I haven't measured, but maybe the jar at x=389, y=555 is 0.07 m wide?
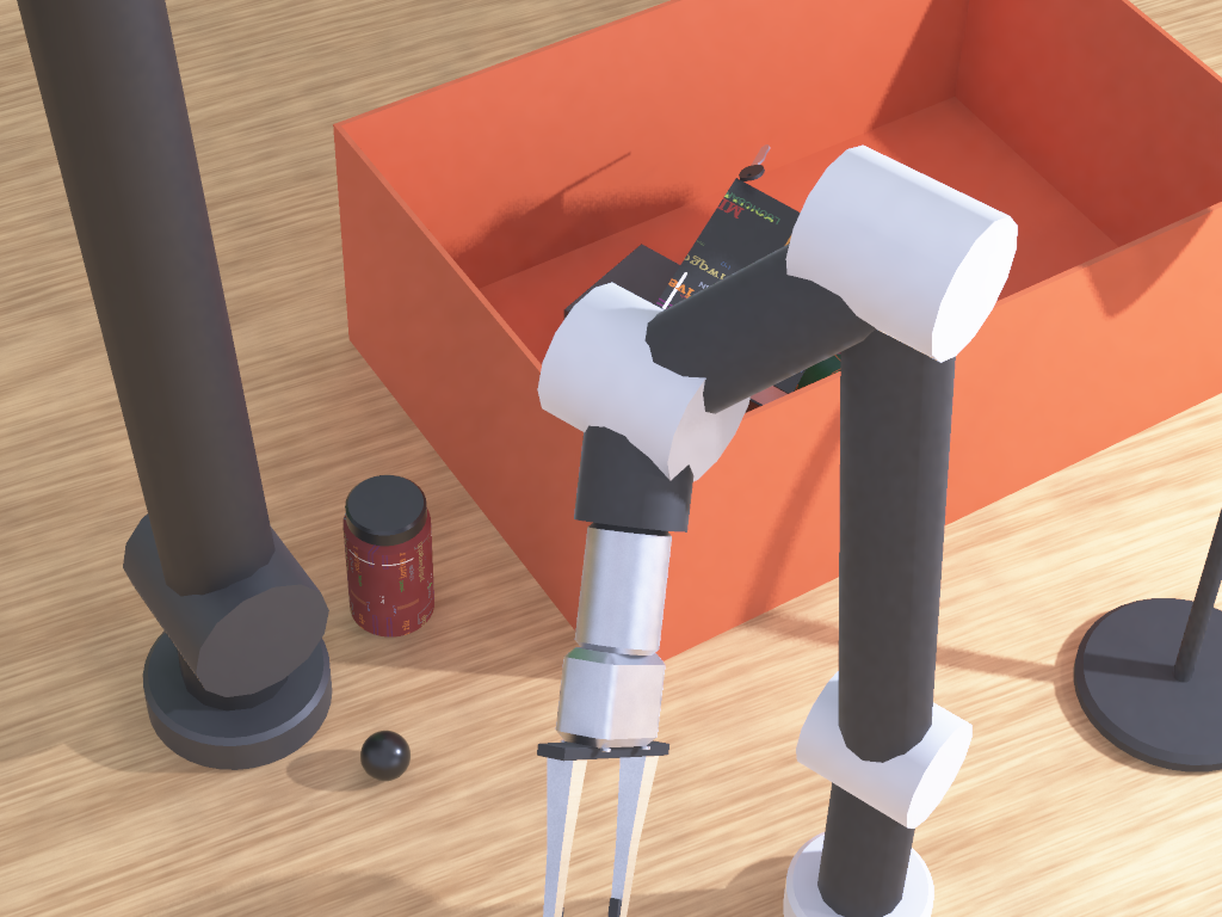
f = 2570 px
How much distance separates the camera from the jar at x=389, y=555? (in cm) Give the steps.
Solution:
True span ≈ 5.8 cm
Endpoints: (347, 559), (431, 552)
Span in the image = √((431 - 347)² + (559 - 552)²) = 84 px
Distance from the camera = focal length · true span / span in the image = 2570 · 5.8 / 84 = 177.5 cm
